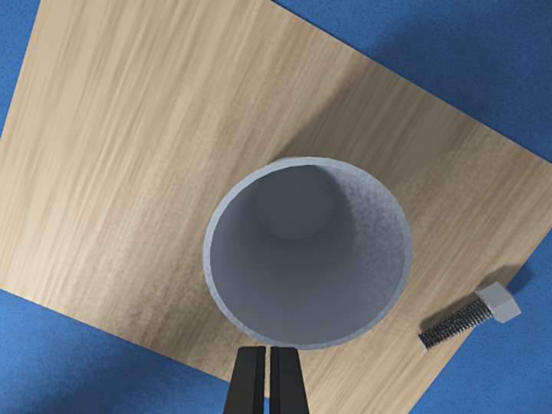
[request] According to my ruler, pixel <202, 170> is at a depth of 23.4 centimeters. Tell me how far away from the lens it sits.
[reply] 23.4 centimeters
